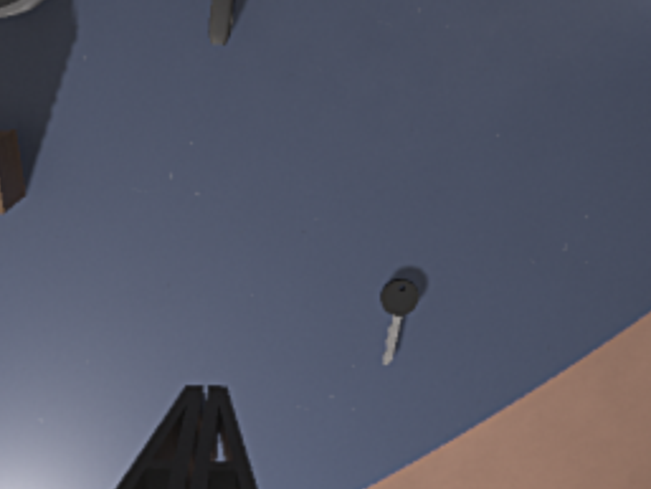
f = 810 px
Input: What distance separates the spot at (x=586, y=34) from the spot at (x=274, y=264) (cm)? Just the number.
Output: 21.4
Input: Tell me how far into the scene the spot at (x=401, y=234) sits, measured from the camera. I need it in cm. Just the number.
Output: 44.4
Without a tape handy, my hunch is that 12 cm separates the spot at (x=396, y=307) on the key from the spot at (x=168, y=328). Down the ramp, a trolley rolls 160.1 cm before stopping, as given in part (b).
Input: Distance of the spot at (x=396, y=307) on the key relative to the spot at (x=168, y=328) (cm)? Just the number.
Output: 13
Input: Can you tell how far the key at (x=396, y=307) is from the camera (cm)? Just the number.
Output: 45.4
